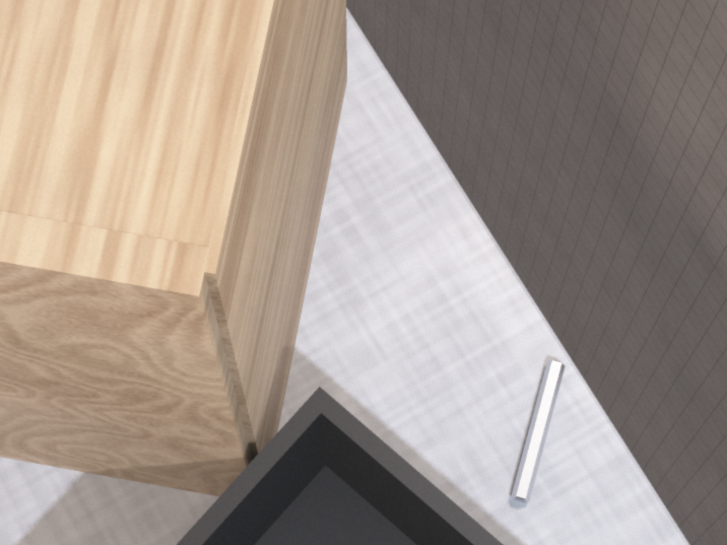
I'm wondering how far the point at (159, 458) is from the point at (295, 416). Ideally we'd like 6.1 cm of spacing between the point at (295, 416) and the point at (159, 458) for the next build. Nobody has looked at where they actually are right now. It's about 7.8 cm.
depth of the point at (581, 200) Maybe 146 cm.
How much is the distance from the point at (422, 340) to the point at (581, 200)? My estimate is 47.1 cm.
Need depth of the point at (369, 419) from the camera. Its depth is about 100.3 cm.
